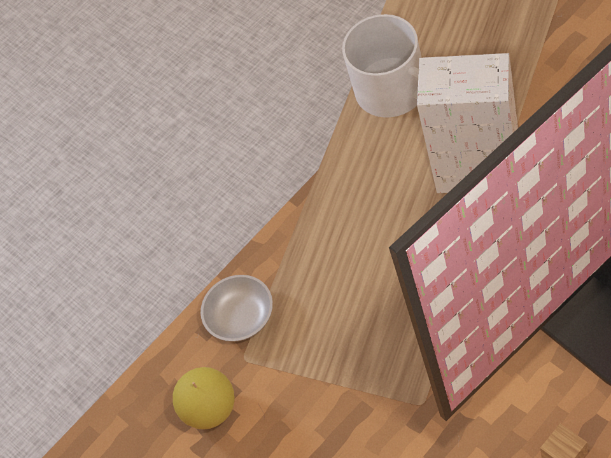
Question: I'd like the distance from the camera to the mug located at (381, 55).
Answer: I'd estimate 165 cm.

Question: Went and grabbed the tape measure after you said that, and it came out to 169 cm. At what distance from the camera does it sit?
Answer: I'll go with the given 169 cm.

